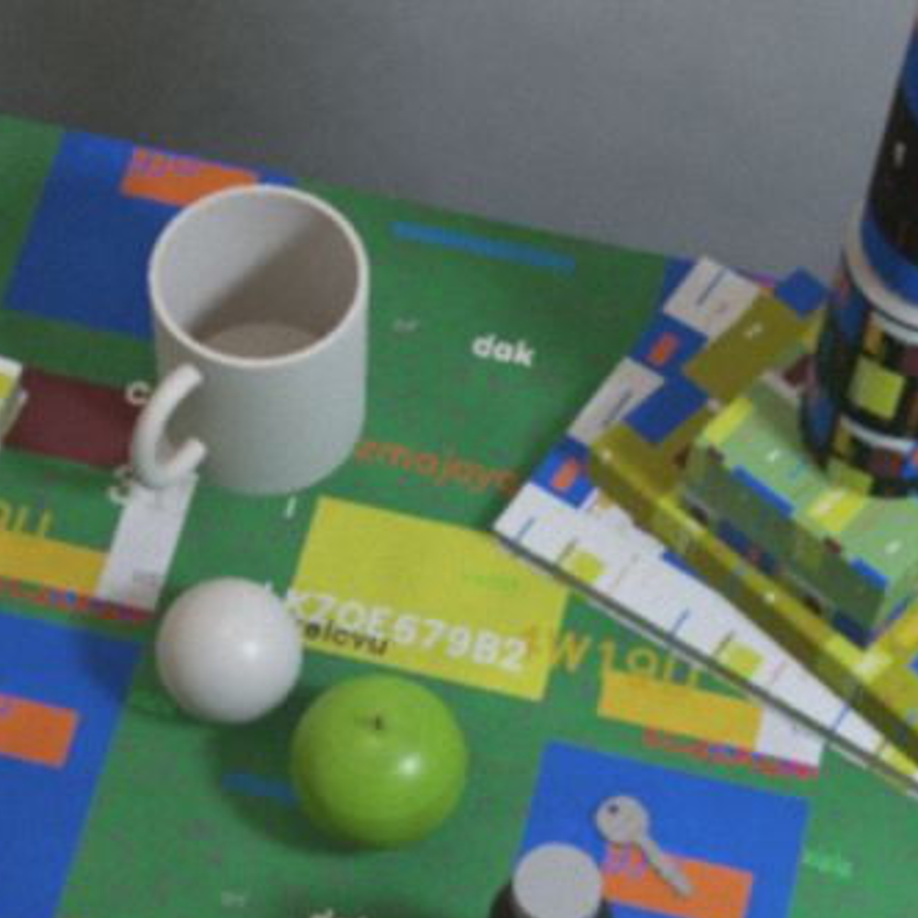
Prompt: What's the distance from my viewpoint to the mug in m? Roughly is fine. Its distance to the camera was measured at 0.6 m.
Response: 0.6 m

